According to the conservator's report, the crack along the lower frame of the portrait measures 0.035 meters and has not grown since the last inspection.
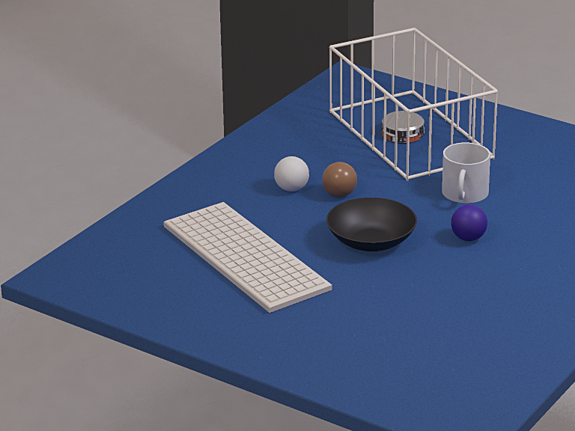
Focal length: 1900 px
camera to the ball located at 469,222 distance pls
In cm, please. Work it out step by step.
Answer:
Real size ~ 6.5 cm
Opposite edges: (451, 222), (487, 222)
Size in pixels = 487 - 451 = 36 px
Distance = focal length * real size / size in pixels = 1900 * 6.5 / 36 = 343.1 cm
